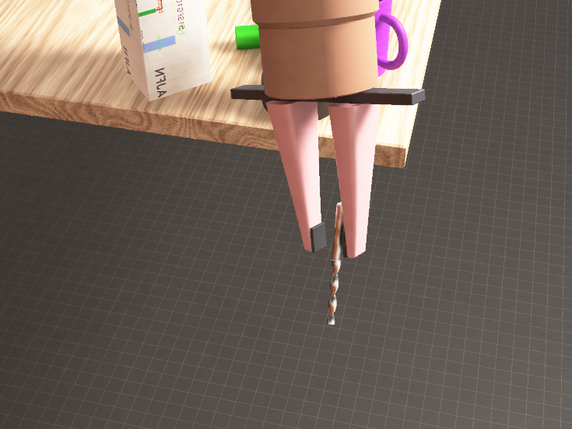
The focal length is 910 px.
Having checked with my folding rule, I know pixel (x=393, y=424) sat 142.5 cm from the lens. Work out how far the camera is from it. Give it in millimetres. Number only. 1425
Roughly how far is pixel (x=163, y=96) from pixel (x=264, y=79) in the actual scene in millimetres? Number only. 459
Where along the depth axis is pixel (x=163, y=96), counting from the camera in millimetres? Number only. 881
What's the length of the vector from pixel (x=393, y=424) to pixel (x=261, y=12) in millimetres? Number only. 1107
